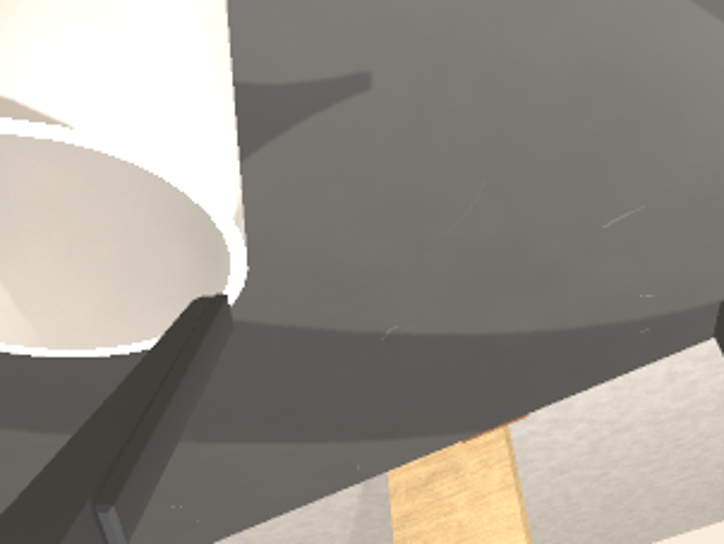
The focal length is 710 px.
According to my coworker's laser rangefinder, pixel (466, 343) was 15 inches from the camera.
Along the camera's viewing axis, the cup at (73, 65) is 5 inches out.
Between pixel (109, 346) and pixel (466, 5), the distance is 5 inches.
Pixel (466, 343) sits 15 inches from the camera.
